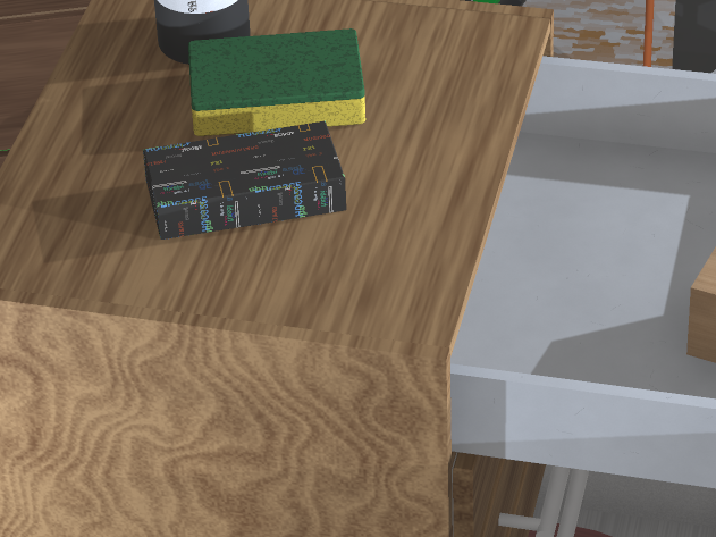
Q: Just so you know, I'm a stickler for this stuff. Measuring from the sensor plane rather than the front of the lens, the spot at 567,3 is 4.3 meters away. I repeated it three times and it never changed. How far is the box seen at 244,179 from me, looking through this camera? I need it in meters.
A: 1.63 meters.
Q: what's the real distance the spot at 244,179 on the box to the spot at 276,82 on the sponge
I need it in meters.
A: 0.1 meters.
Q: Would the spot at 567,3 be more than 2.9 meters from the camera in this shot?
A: Yes.
